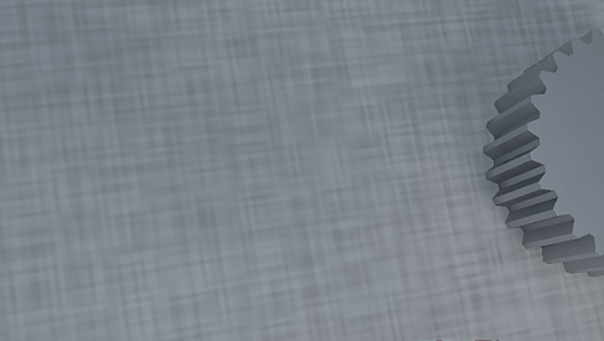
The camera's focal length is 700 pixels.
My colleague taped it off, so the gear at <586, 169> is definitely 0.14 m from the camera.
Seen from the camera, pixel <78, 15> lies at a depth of 0.143 m.
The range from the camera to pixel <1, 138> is 0.134 m.
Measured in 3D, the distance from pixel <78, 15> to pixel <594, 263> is 0.118 m.
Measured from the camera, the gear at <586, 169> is 0.14 m away.
